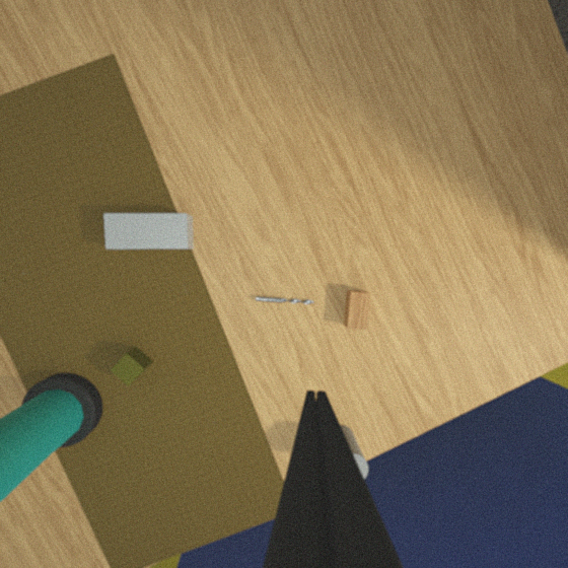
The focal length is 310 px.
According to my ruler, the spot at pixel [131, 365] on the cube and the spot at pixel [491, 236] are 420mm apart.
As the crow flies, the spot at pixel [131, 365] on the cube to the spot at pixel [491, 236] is 420mm.
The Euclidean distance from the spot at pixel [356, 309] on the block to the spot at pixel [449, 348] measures 128mm.
